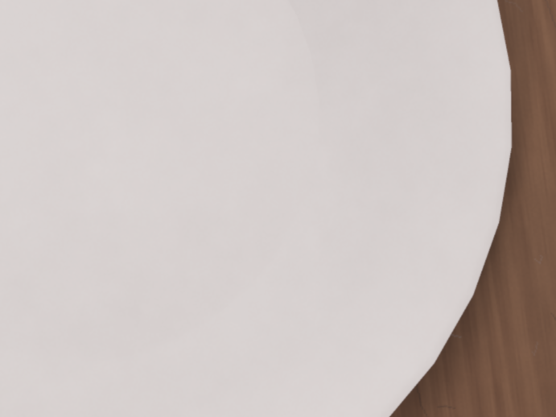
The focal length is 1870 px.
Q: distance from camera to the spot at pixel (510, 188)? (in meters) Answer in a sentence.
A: That's 0.558 m.
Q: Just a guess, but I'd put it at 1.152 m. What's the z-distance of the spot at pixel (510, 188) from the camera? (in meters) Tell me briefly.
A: 0.558 m from the camera.
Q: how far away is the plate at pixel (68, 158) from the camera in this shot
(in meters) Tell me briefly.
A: Approximately 0.548 m.
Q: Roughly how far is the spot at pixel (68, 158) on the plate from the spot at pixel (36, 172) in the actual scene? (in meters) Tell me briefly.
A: Approximately 0.01 m.
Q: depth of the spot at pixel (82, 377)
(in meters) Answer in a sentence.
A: The camera is 0.538 m from the spot at pixel (82, 377).
